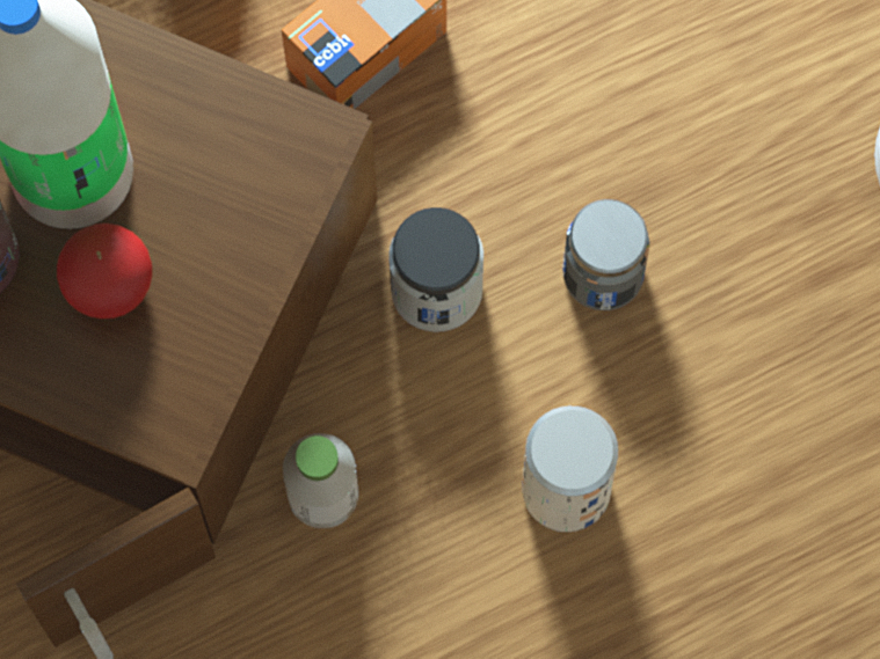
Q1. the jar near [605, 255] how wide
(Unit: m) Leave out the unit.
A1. 0.06

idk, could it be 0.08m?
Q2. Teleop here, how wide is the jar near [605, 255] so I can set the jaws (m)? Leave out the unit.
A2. 0.06

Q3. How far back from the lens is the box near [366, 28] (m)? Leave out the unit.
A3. 2.38

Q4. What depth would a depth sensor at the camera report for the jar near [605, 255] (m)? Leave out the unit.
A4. 2.31

